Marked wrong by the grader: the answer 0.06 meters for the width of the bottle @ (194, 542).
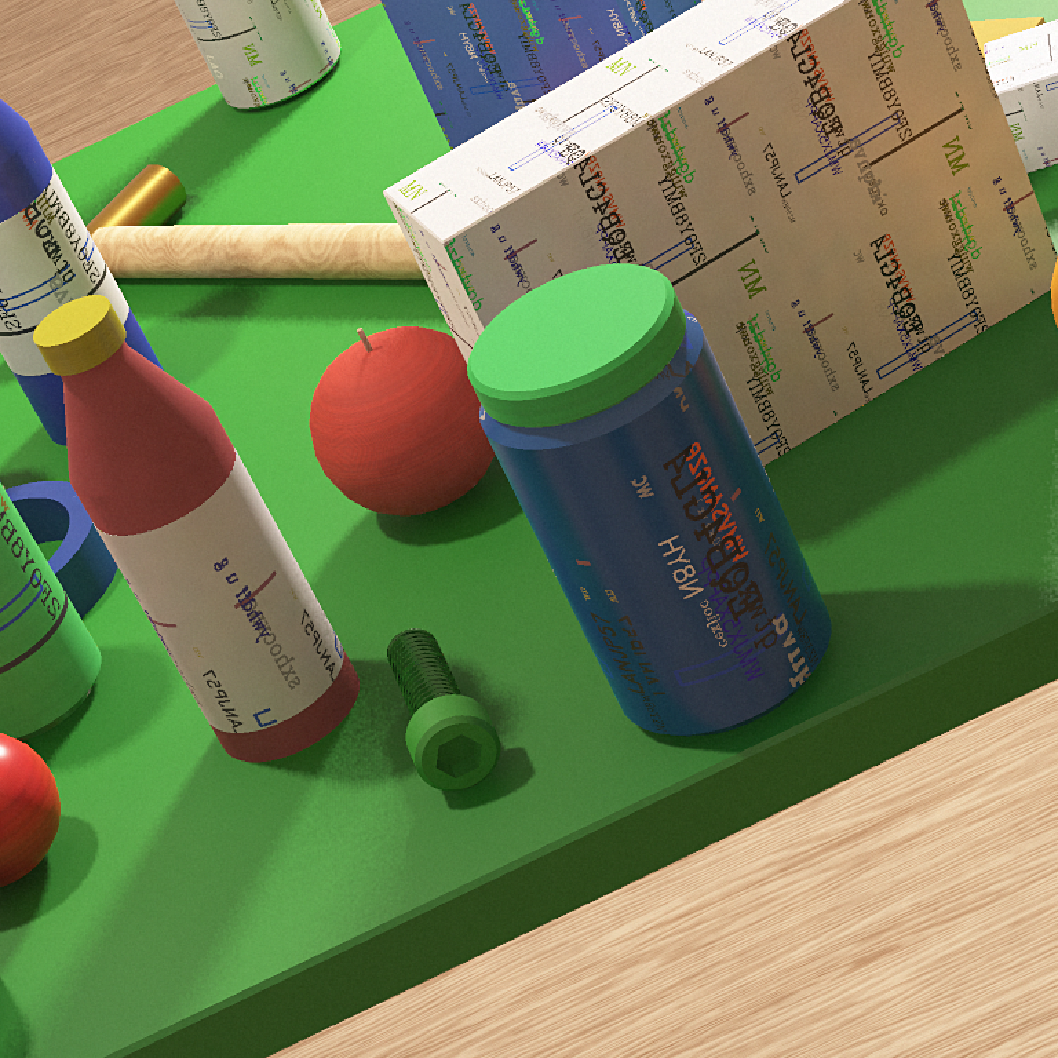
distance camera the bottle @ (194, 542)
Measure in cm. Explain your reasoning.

Real span ≈ 5.7 cm
Endpoints: (117, 565), (254, 486)
Span in pixels = sqrt((254 - 117)^2 + (565 - 486)^2) = 158 px
Focal length ≈ 3440 px
Distance from the camera = focal length * real span / span in pixels = 3440 * 5.7 / 158 = 124.1 cm
